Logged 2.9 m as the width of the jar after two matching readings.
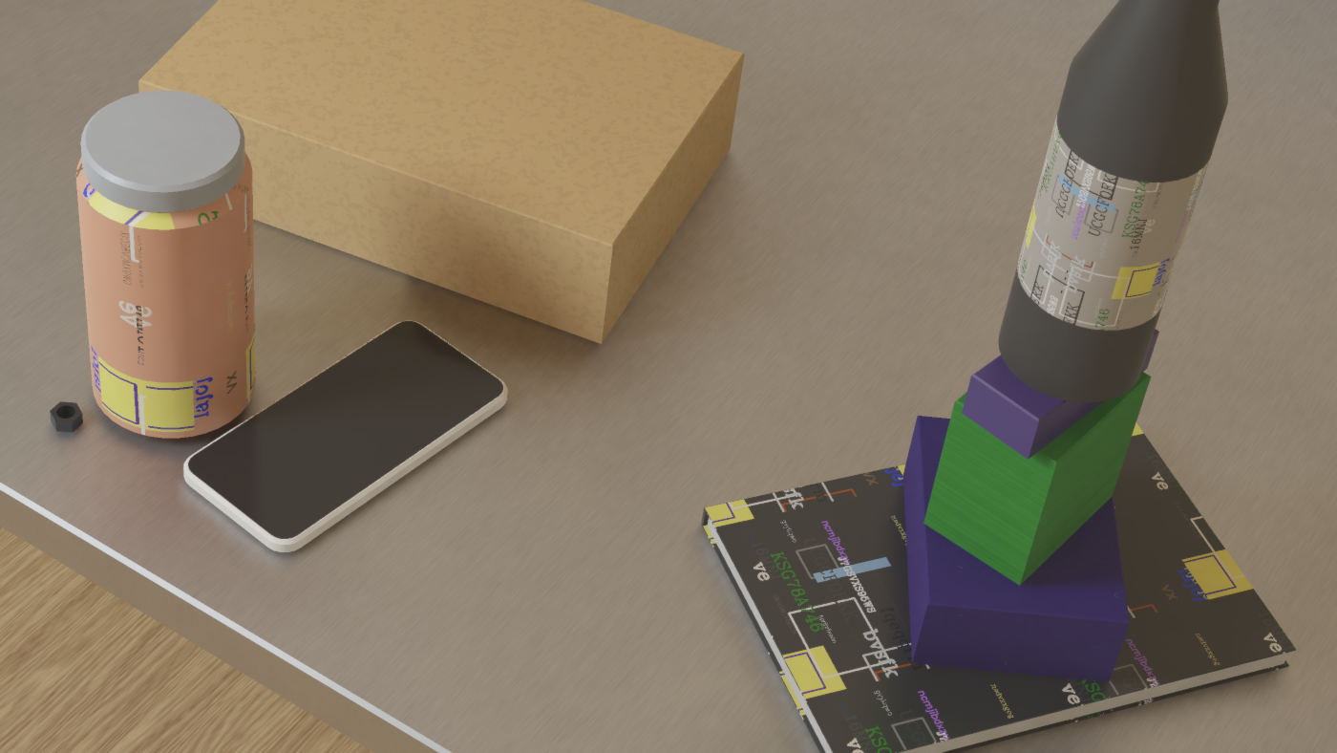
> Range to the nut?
45.4 inches
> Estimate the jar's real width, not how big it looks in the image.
That 2.9 m doesn't fit this picture. I'd estimate 2.9 inches.
